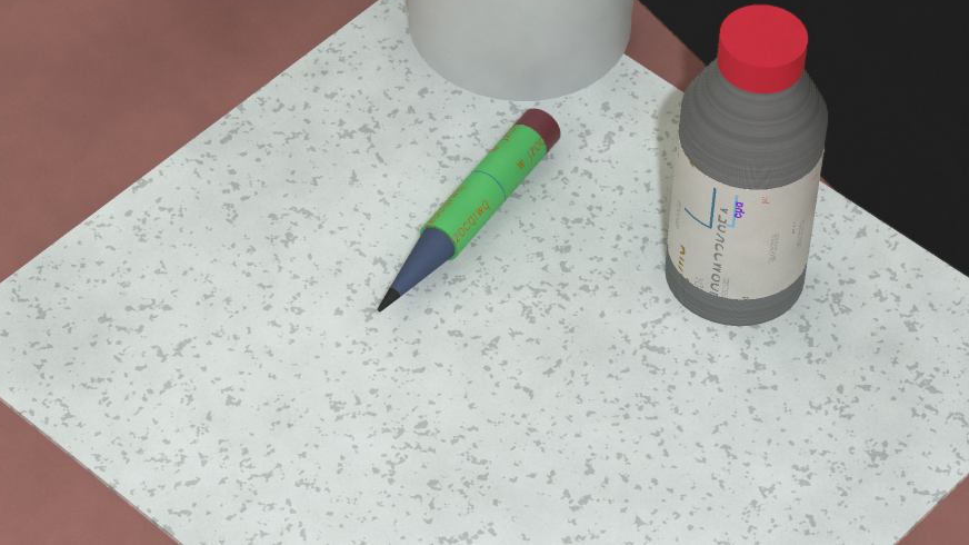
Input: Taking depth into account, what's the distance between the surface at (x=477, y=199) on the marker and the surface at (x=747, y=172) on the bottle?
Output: 0.12 metres
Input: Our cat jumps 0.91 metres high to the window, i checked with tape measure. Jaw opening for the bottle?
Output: 0.05 metres
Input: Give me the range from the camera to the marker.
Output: 1.29 metres
